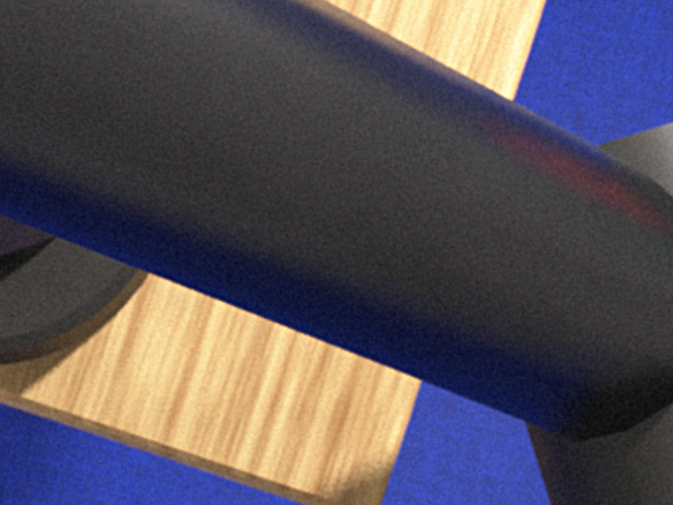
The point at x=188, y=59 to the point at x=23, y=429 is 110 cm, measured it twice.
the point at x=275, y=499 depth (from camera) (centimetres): 153.3
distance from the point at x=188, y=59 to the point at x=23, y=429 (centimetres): 110
